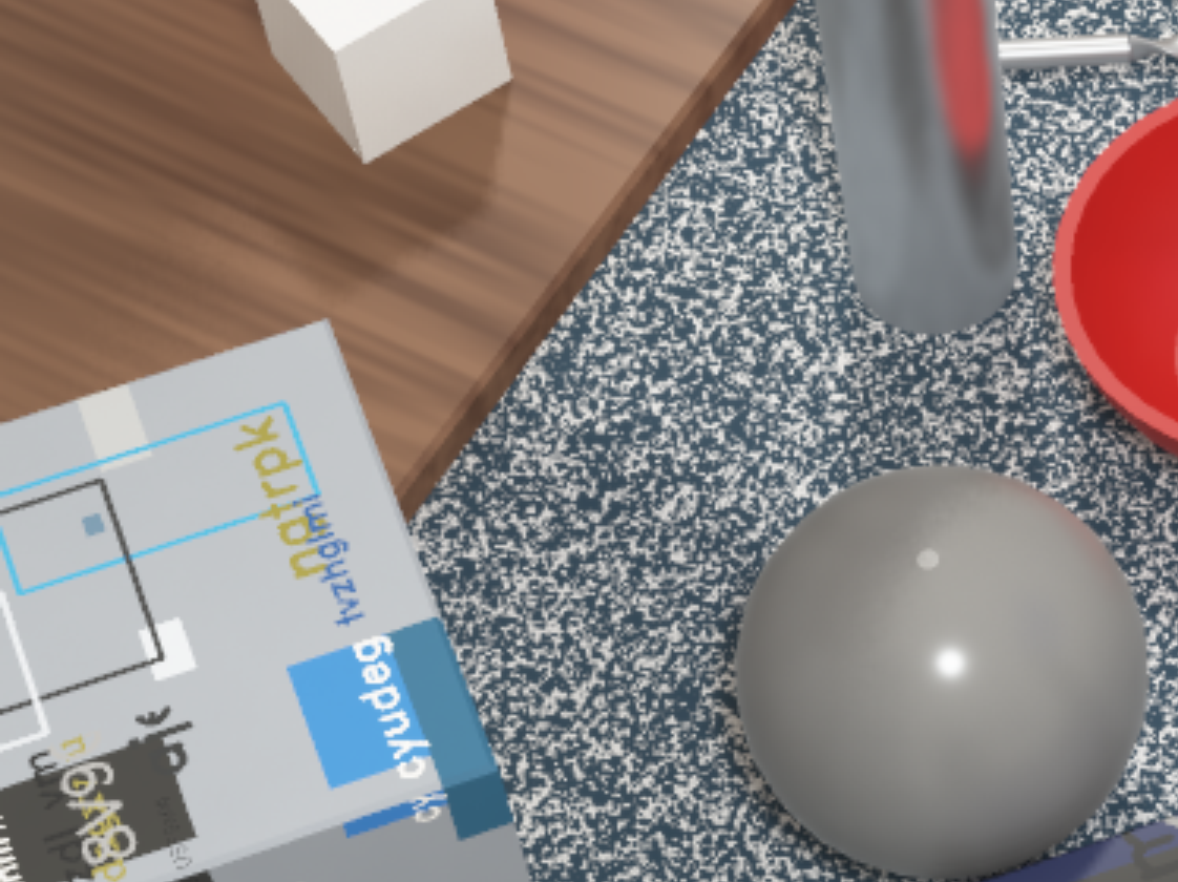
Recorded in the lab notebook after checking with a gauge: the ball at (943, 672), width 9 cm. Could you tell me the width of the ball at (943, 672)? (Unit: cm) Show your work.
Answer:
Physical size ≈ 9.0 cm (as stated)
No estimate is needed, so the answer is 9.0 cm.
